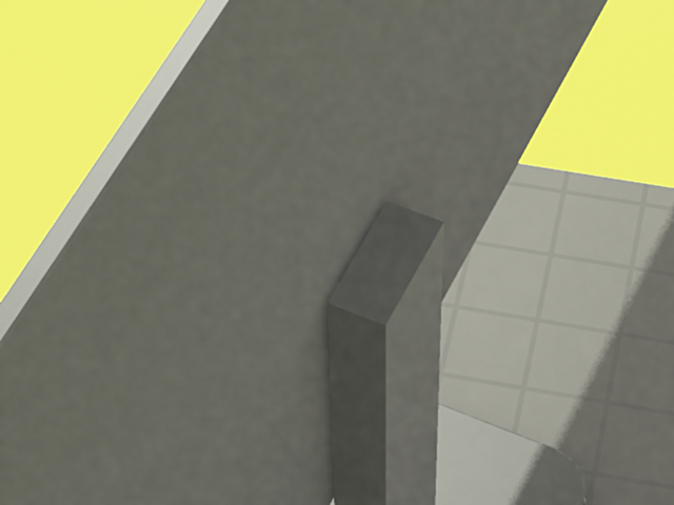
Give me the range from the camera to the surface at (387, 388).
around 39.3 inches
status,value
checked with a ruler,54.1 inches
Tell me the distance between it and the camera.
54.1 inches
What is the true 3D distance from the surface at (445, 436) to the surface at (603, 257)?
around 7.9 inches
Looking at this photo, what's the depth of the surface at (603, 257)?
around 71.7 inches
